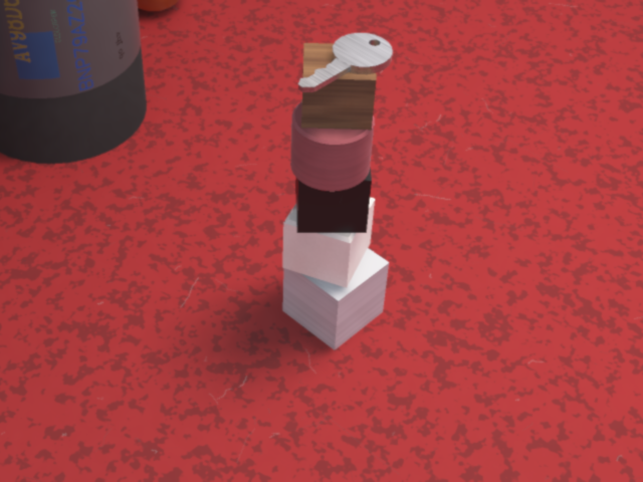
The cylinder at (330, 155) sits 351mm from the camera.
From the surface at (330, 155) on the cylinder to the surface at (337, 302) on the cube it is 73mm.
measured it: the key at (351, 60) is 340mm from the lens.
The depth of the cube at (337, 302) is 401mm.
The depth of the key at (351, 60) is 340mm.
